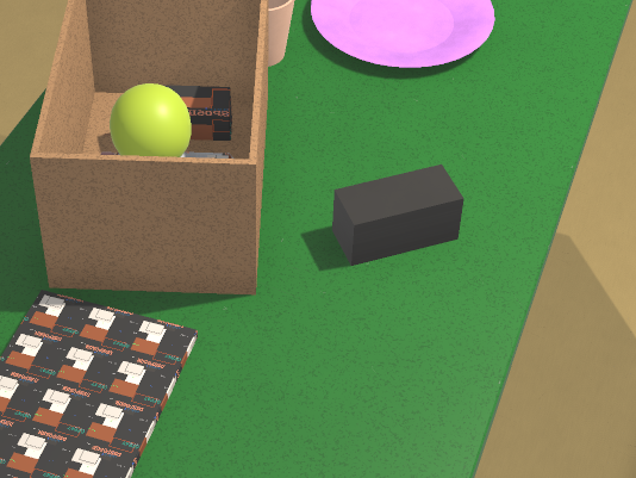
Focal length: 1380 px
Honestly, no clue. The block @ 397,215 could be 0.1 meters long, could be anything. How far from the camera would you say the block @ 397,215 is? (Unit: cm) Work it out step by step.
Actual size ≈ 13.3 cm
Edge pixels: (332, 230), (463, 197)
Apparent size = √((463 − 332)² + (230 − 197)²) = 135 px
Depth = focal length × actual size ÷ apparent size = 1380 × 13.3 ÷ 135 = 136.0 cm
